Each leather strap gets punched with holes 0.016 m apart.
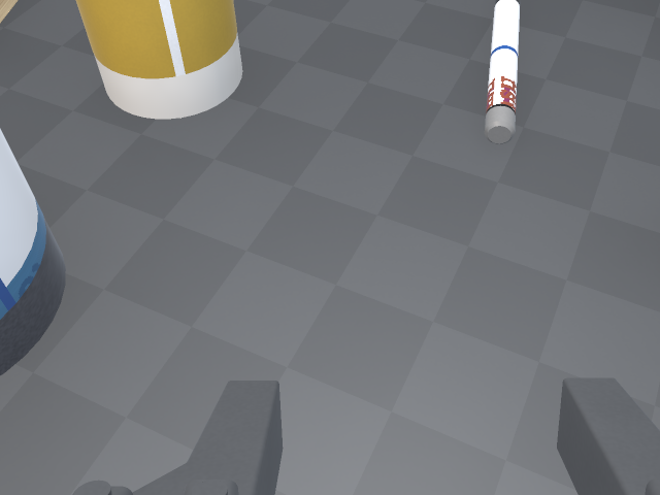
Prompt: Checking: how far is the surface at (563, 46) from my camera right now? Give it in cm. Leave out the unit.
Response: 23.3

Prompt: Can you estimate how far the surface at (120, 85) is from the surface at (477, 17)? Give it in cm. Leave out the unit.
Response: 12.5

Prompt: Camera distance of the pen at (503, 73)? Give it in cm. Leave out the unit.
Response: 21.1

